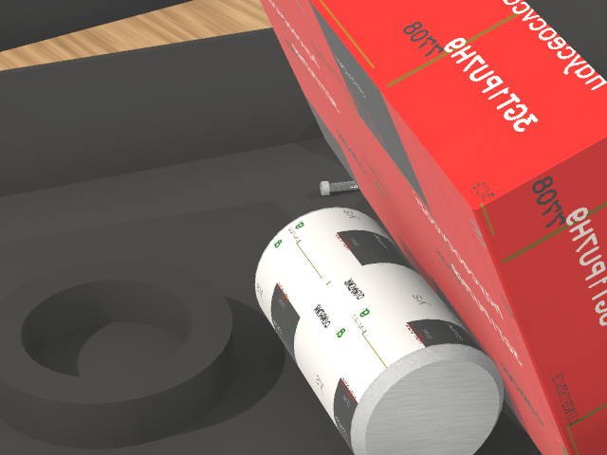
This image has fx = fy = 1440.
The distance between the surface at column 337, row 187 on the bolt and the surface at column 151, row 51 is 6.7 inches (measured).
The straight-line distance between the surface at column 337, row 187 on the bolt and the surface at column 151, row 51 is 6.7 inches.
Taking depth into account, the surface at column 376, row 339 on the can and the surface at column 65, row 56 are 24.9 inches apart.
